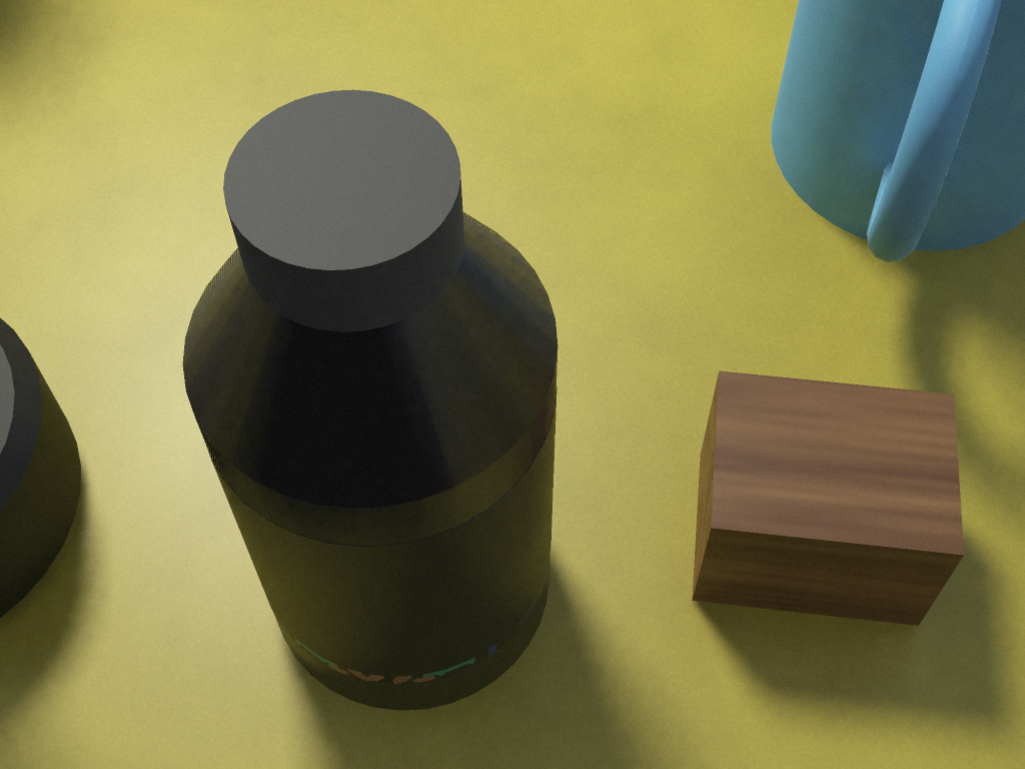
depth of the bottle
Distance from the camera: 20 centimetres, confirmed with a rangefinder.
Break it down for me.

Depth = 20.0 cm (from the question)
No estimate is needed, so the answer is 20.0 cm.
